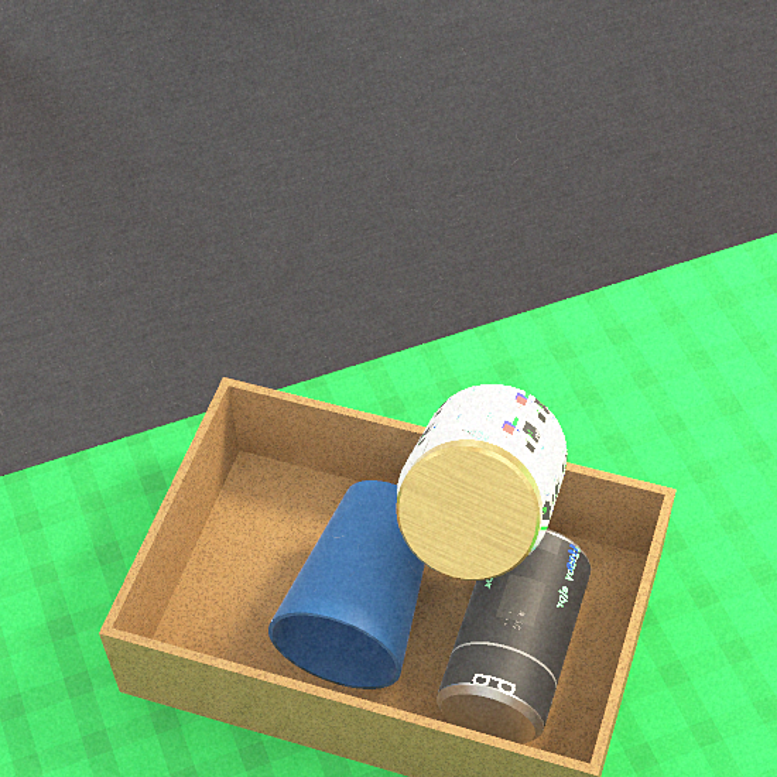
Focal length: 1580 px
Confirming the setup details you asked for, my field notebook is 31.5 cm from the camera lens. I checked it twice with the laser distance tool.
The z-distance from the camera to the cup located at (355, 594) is 92.9 cm.
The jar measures 8.5 cm across.
